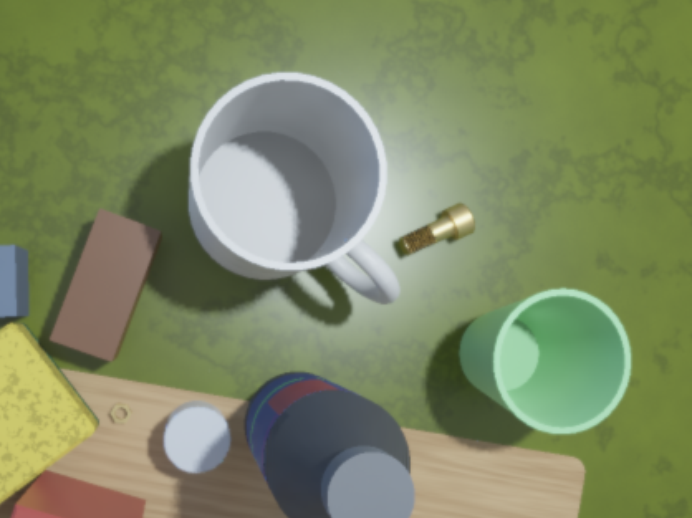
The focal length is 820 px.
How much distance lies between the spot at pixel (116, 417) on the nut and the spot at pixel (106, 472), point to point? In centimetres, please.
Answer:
3.1
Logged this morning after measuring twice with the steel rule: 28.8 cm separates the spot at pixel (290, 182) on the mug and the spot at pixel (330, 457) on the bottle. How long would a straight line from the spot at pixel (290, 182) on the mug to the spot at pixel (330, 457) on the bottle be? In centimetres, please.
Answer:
28.8
